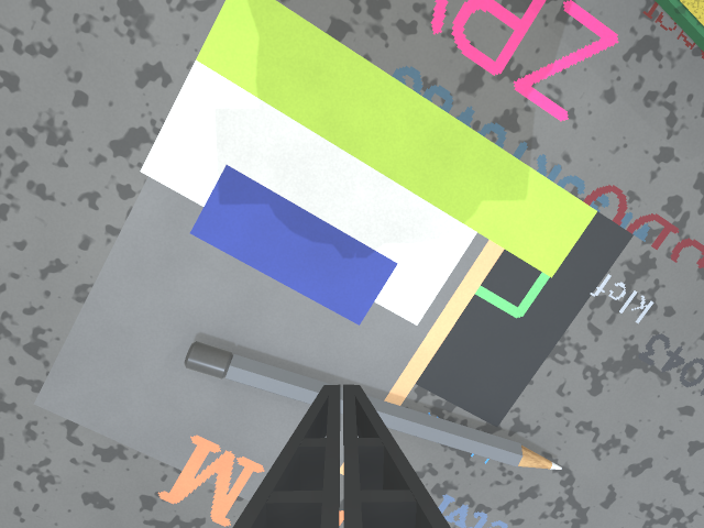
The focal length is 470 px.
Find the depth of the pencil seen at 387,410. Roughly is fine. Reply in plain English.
The depth of the pencil seen at 387,410 is 0.15 m.

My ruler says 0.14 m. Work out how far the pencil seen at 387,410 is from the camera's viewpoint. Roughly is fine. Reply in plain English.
The distance between the lens and the pencil seen at 387,410 is 0.14 m.

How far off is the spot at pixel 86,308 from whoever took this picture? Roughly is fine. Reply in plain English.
The range from the camera to the spot at pixel 86,308 is 0.13 m.

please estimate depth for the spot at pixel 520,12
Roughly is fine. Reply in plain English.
The depth of the spot at pixel 520,12 is 0.12 m.

